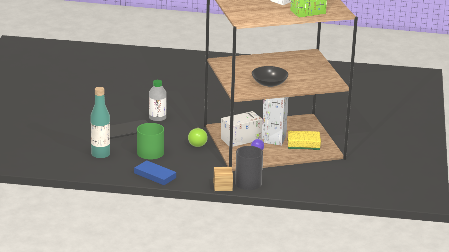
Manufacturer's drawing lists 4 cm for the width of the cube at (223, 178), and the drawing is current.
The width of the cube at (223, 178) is 4 cm.
